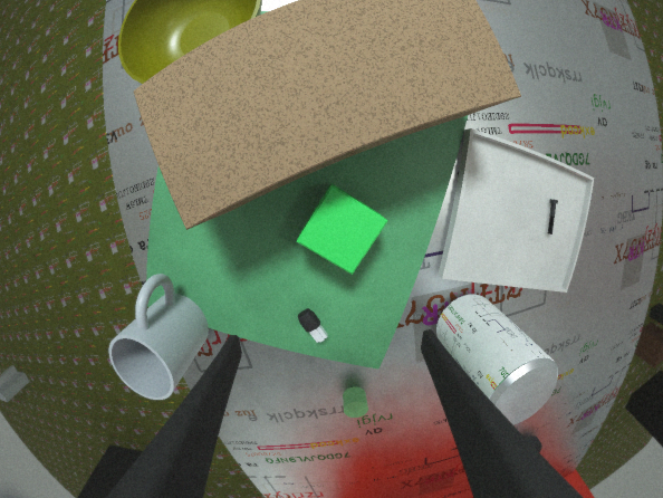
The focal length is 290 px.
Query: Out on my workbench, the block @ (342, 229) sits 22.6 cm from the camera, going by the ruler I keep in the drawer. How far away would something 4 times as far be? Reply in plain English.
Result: That comes to 90.4 cm.
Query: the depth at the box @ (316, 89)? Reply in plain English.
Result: 15.7 cm from the camera.
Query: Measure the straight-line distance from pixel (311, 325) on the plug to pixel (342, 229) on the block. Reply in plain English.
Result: It comes to 11.6 cm.
